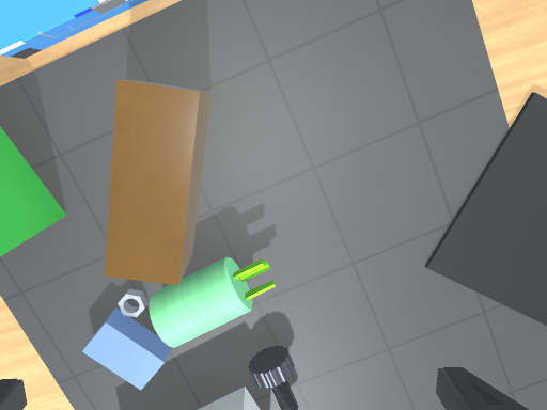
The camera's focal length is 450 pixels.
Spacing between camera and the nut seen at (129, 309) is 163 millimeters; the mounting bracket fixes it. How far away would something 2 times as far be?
326 millimeters.
